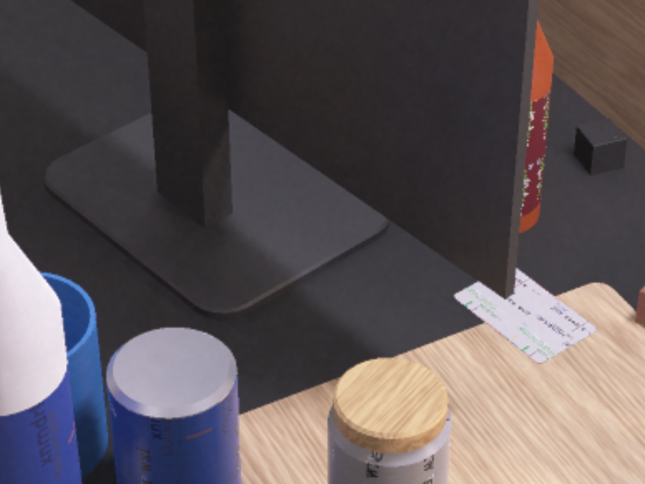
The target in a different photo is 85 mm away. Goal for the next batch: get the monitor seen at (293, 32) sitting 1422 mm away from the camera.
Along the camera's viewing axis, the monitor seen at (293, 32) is 1171 mm out.
